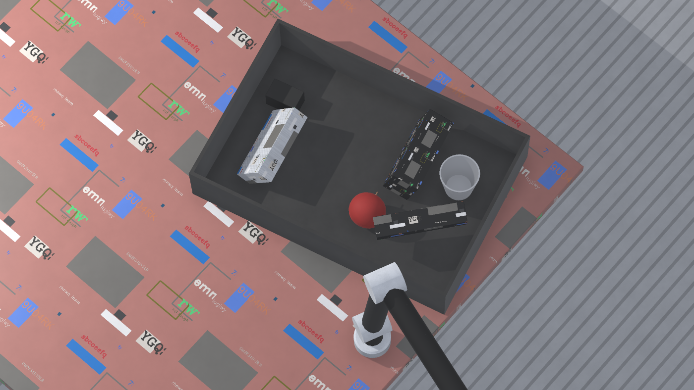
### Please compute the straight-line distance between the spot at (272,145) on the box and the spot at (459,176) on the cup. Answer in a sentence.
It's about 0.41 m.

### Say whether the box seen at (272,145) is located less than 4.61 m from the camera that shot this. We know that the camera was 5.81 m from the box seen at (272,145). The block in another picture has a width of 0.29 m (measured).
no

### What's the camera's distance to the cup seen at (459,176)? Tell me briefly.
5.88 m from the camera.

